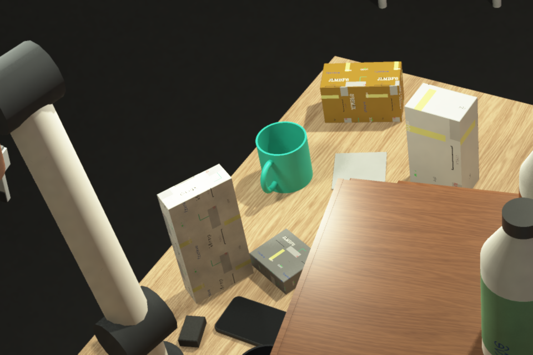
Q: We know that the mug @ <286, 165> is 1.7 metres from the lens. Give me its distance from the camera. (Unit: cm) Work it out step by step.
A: Distance ≈ 170.0 cm (as stated)
There's nothing to calculate: the depth is 170.0 cm.
